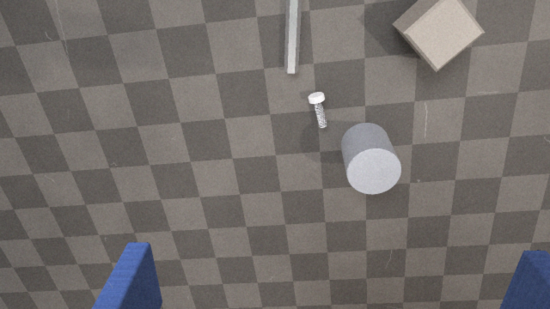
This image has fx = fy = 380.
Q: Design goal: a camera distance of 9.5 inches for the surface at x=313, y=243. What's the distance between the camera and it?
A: 11.1 inches
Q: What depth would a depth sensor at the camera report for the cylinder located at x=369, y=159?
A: 8.1 inches
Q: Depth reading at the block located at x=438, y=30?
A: 7 inches
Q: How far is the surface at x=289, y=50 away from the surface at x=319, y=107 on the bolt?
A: 1.5 inches
